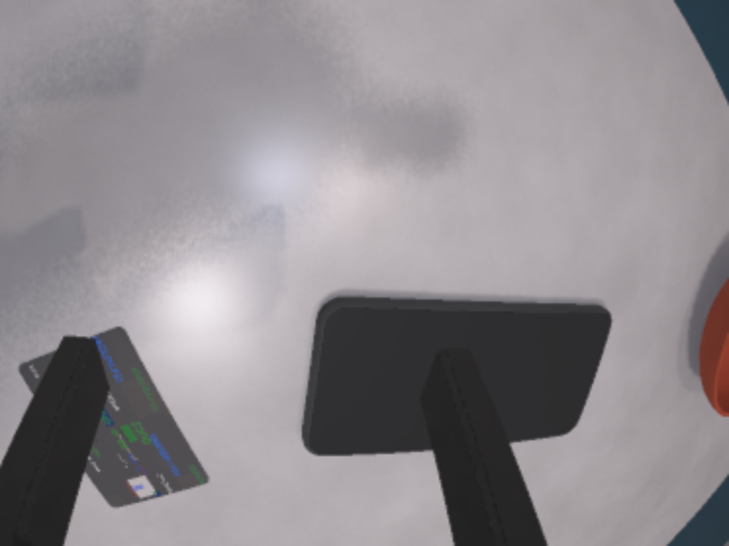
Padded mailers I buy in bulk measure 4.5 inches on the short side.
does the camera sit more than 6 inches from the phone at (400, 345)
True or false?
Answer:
True.
